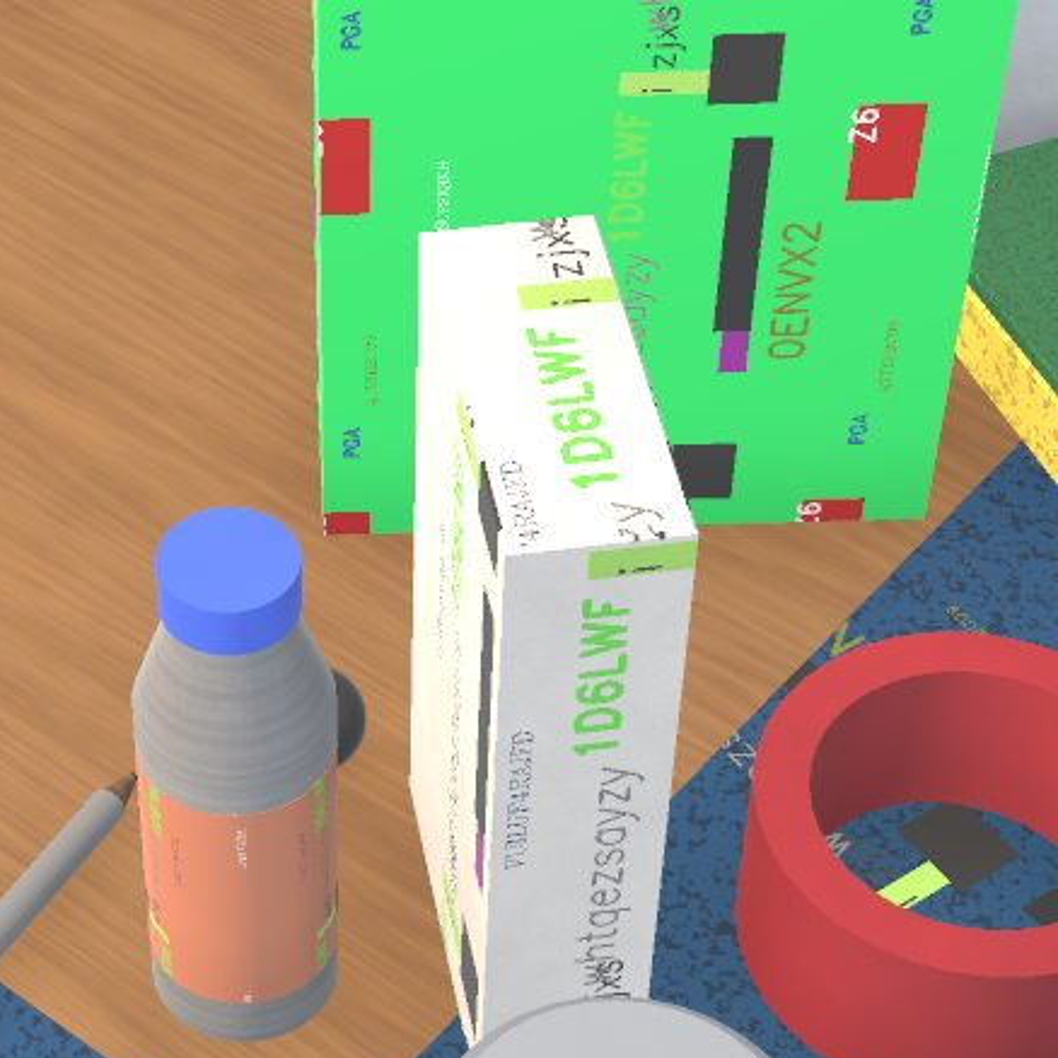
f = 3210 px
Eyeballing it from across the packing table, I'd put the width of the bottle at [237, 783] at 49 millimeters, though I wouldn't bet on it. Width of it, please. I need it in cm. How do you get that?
Depth ≈ 69.1 cm
Edges: (138, 774), (336, 774)
Span in the image = 336 - 138 = 198 px
True span = depth * span in the image / focal length = 69.1 * 198 / 3210 = 4.3 cm
